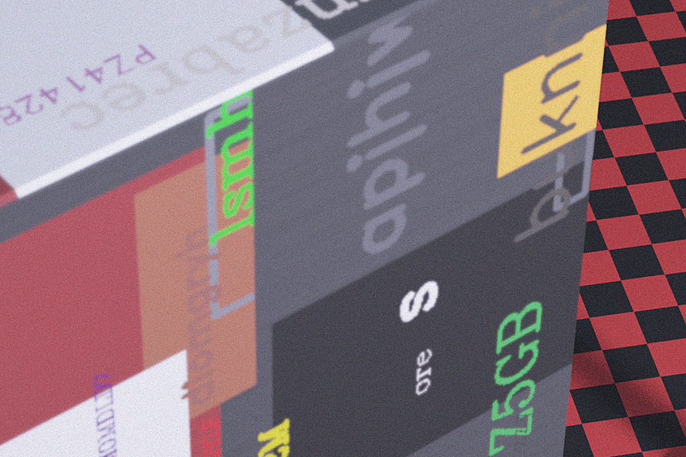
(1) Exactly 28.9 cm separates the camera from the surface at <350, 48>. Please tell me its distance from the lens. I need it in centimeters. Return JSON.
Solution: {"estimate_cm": 28.9}
